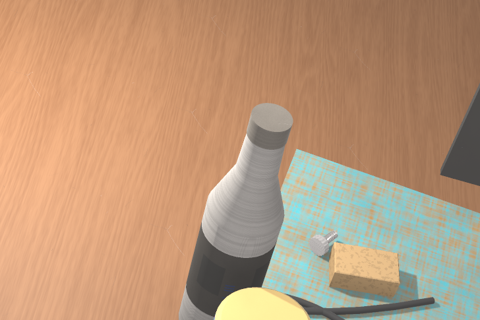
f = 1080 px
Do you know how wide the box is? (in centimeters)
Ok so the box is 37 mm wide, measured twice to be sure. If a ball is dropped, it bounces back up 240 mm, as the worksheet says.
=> 3.7 centimeters
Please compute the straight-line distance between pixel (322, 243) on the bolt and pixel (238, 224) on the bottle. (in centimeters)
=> 18.2 centimeters
